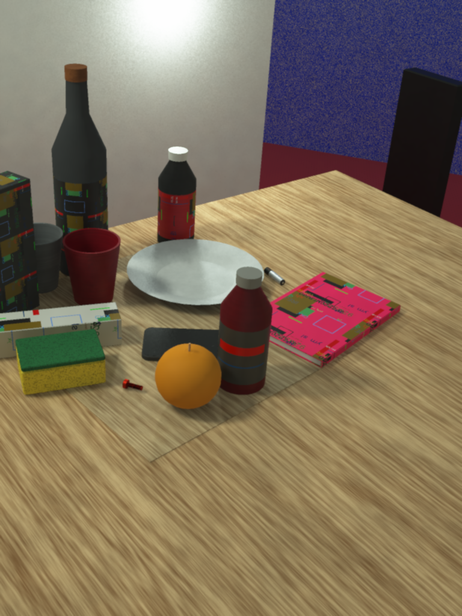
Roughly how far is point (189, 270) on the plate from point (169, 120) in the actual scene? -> ~526 millimeters.
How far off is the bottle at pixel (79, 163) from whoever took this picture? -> ~1066 millimeters.
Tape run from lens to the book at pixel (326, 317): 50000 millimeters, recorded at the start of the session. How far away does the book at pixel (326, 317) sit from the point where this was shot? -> It looks closer to 1084 millimeters, so I'd double-check that 50000 millimeters.
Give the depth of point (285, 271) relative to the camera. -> ~1219 millimeters.
